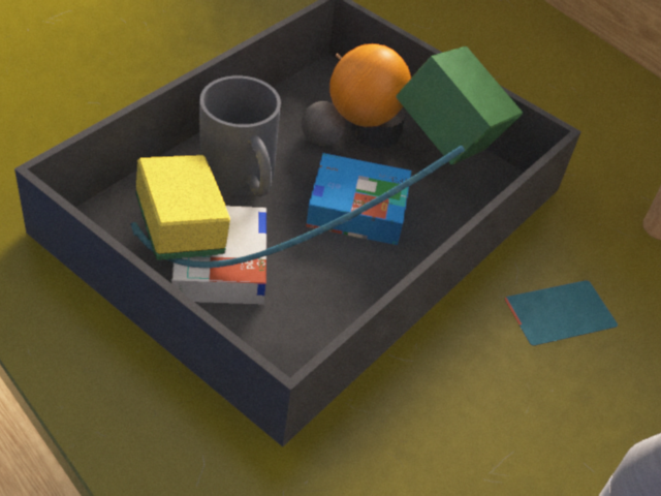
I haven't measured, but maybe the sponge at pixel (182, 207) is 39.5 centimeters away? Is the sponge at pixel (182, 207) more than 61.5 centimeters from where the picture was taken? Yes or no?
yes
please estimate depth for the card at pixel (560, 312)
around 82 centimeters
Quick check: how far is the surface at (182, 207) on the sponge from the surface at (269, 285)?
around 10.4 centimeters
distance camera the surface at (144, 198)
around 78 centimeters
